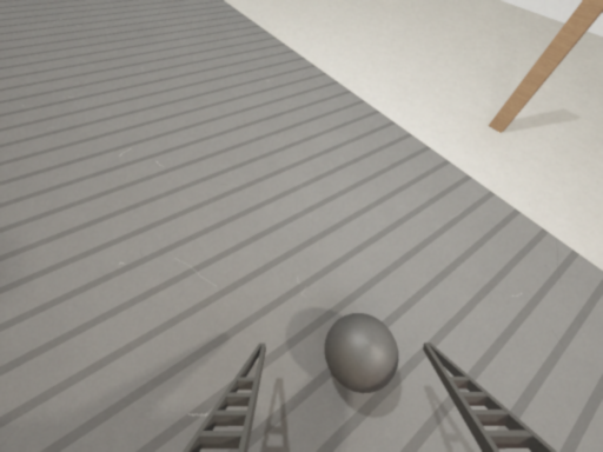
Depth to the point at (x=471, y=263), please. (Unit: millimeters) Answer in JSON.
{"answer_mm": 221}
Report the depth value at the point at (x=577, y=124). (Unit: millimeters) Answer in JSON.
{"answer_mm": 1687}
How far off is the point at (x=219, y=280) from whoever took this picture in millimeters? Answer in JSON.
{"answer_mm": 195}
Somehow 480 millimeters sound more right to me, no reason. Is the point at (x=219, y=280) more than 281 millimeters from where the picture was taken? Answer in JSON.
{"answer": false}
